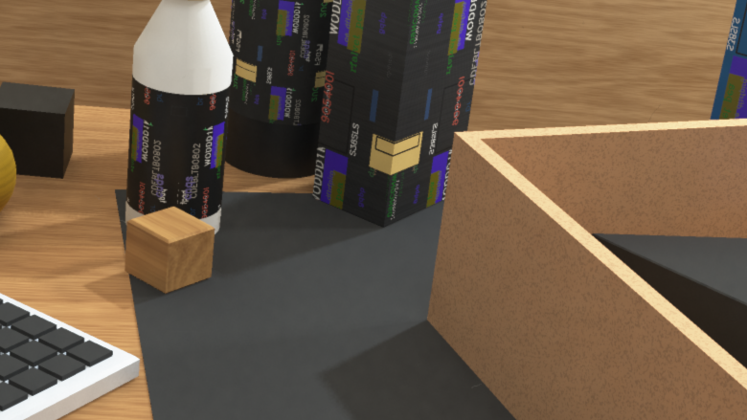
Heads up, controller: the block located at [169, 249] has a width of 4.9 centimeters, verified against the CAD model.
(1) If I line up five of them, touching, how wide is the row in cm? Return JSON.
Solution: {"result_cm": 24.5}
